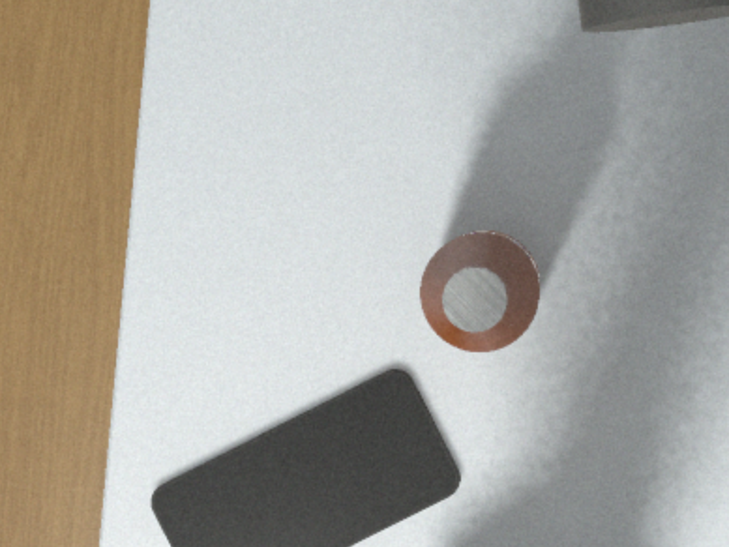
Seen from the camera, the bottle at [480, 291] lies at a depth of 1187 mm.
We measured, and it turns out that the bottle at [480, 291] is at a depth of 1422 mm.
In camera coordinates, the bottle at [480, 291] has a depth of 1422 mm.
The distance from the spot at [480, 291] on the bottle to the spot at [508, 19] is 325 mm.
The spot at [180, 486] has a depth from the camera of 1707 mm.
